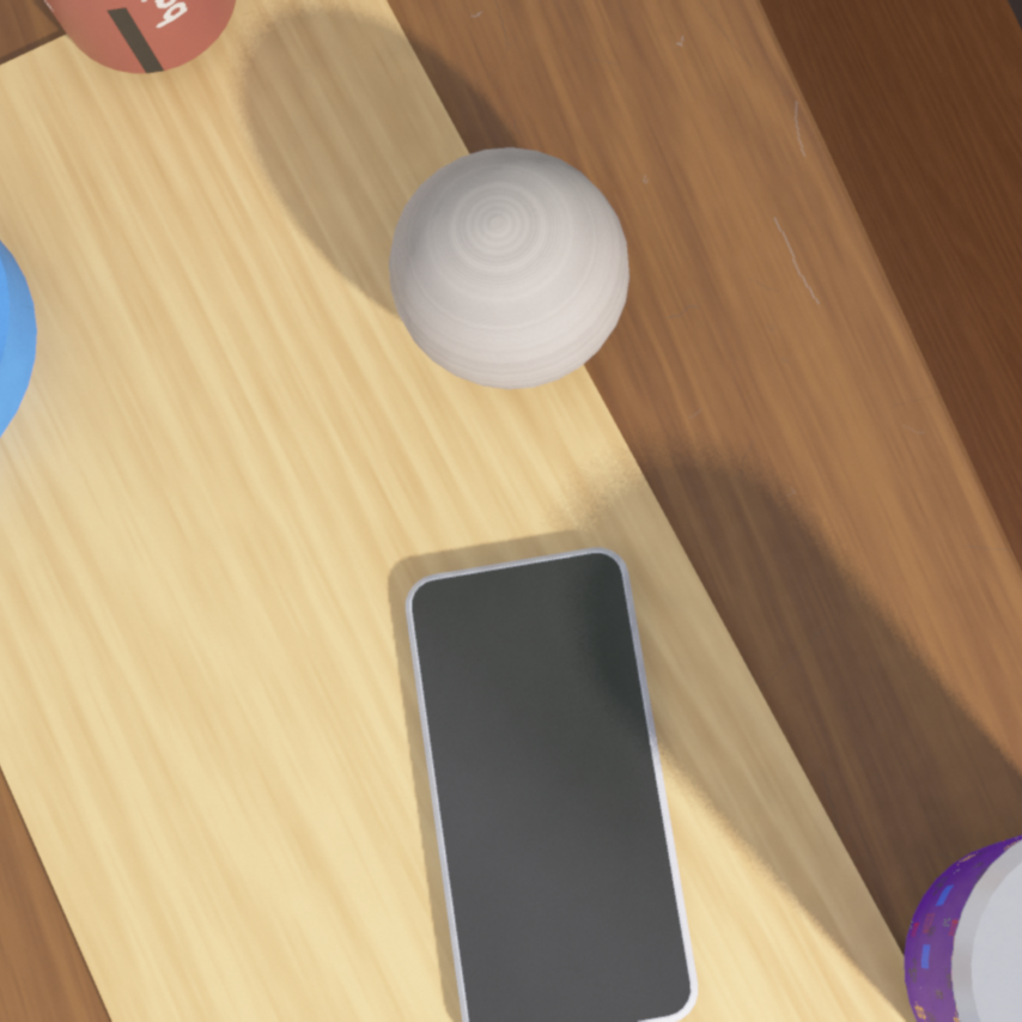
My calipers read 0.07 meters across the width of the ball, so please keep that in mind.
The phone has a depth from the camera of 0.541 meters.
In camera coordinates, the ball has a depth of 0.514 meters.
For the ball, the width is 0.07 meters.
